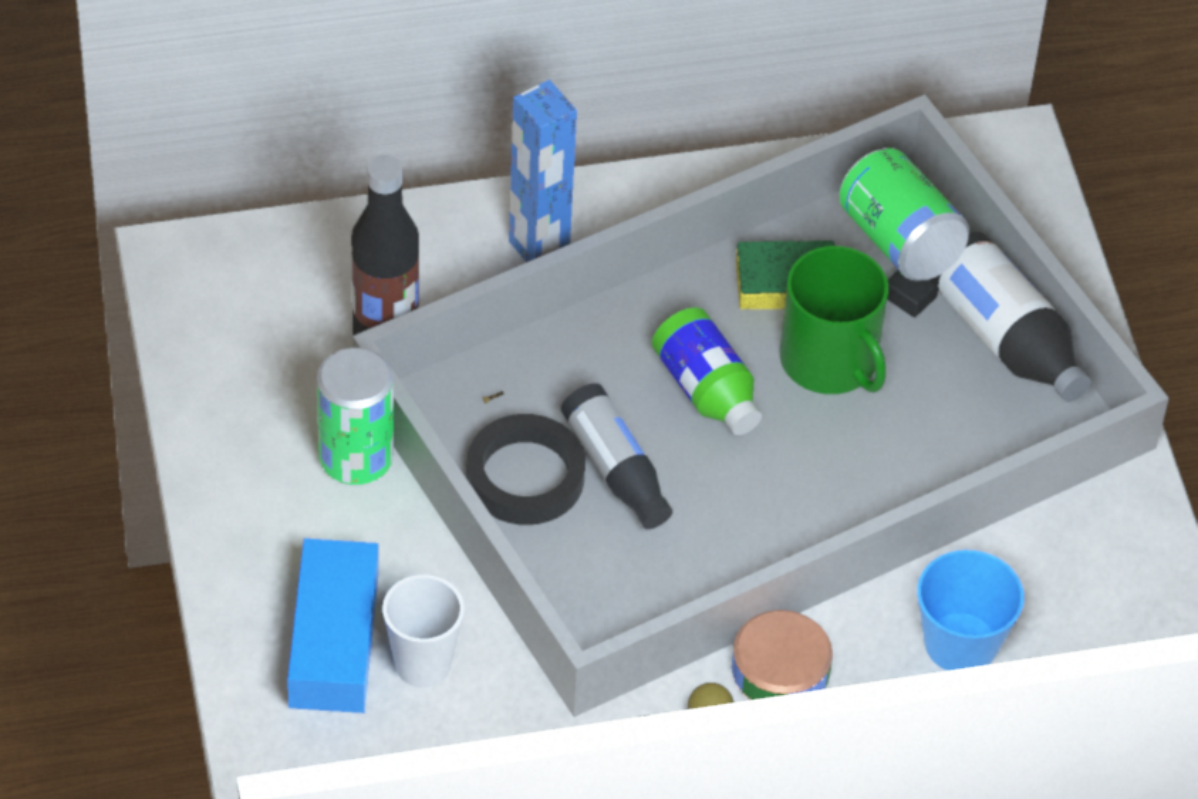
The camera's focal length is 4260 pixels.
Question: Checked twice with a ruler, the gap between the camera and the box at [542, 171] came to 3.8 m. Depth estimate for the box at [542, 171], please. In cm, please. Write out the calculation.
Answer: Depth ≈ 380.0 cm (your figure)
So the depth is 380.0 cm.
